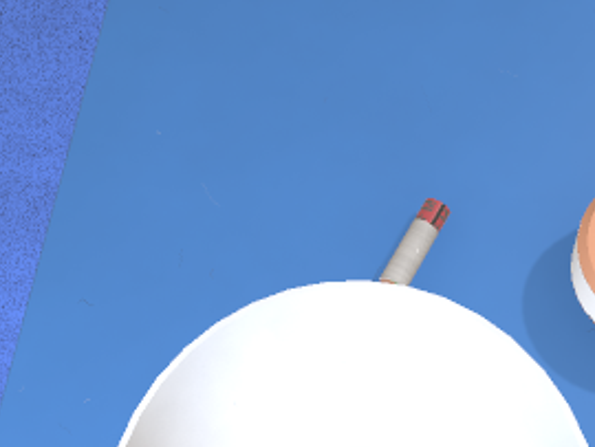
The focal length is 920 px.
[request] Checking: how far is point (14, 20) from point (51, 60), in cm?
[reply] 12.7
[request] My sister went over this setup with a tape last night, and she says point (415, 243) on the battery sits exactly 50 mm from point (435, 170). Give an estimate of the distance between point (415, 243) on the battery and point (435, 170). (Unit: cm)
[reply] 5
